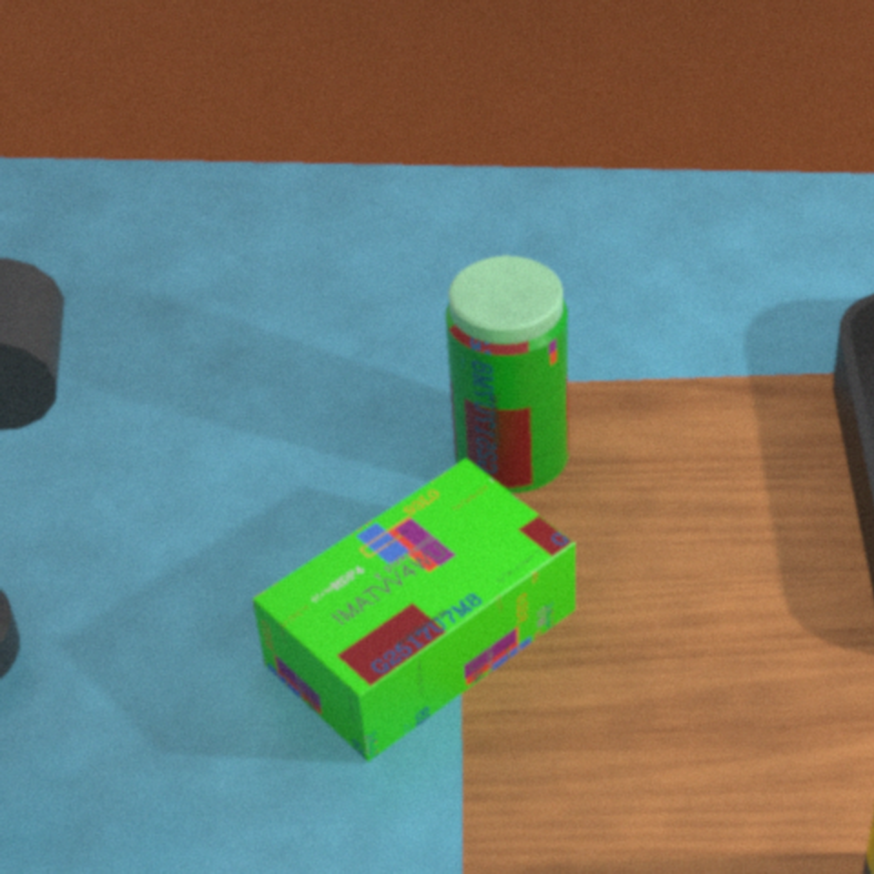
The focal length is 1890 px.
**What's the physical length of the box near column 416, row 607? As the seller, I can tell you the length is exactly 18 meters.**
It looks closer to 0.187 meters, so I'd double-check that 18 meters.

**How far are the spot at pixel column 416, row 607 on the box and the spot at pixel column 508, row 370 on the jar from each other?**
approximately 0.17 meters

